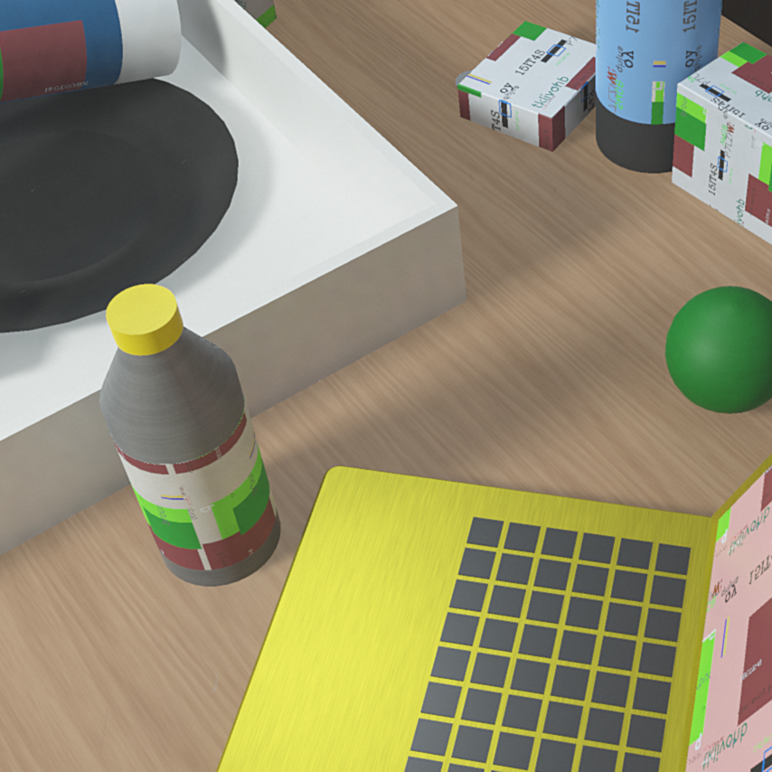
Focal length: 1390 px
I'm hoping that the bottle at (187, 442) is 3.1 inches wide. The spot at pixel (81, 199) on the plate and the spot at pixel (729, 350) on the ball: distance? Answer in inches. 17.2 inches
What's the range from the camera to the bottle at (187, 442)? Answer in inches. 24.3 inches
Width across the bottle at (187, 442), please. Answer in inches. 2.4 inches
